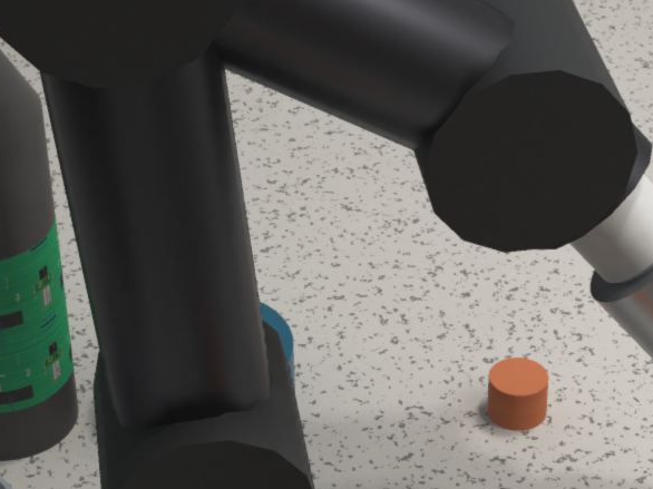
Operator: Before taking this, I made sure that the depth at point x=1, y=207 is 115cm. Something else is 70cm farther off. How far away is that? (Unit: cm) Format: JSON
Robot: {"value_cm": 185}
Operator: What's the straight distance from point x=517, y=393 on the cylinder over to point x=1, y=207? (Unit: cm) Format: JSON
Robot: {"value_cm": 34.6}
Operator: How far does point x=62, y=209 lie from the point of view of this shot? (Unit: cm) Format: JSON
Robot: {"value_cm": 148.2}
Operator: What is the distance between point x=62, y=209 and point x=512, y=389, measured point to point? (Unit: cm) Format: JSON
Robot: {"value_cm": 40.3}
